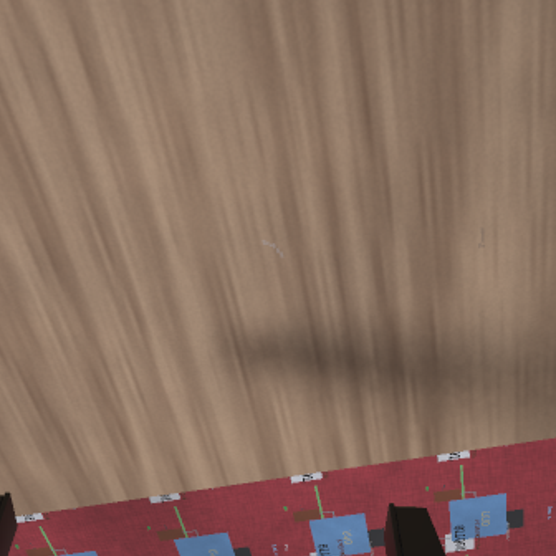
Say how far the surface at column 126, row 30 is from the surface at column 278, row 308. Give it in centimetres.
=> 7
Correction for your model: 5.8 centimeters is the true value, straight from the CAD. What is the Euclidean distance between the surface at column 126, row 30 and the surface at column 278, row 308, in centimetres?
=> 5.8
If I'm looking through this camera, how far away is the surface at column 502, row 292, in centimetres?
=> 15.5
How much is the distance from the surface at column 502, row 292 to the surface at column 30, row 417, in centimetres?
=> 10
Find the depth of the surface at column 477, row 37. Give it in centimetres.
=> 12.7
